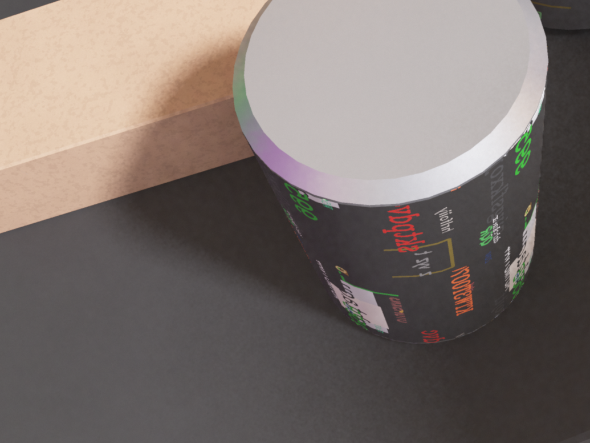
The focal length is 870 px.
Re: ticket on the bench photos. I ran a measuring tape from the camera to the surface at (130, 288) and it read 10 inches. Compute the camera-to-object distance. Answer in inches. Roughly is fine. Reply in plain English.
The z-distance from the camera to the surface at (130, 288) is 10 inches.
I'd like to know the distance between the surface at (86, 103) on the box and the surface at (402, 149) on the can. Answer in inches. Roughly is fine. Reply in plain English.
The 3D distance between the surface at (86, 103) on the box and the surface at (402, 149) on the can comes to 5 inches.
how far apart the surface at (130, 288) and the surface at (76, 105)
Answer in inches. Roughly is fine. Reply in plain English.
A straight line from the surface at (130, 288) to the surface at (76, 105) would be 2 inches long.
